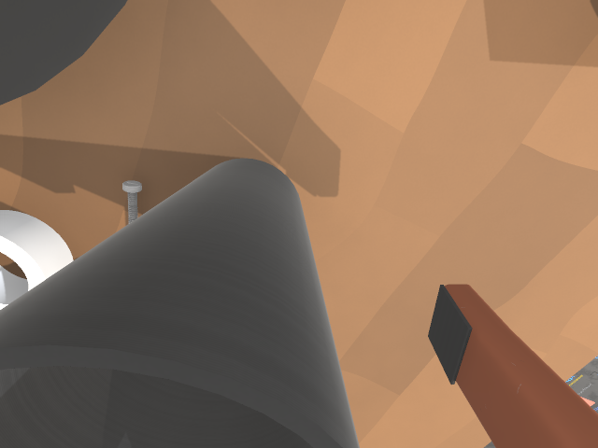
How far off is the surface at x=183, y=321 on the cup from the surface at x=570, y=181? About 17.3 centimetres.
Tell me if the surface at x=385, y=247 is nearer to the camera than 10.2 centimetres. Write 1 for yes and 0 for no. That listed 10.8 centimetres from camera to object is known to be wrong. 0.
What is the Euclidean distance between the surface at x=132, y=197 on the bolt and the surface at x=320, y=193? About 8.4 centimetres.
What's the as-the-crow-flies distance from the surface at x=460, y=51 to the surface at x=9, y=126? About 18.4 centimetres.
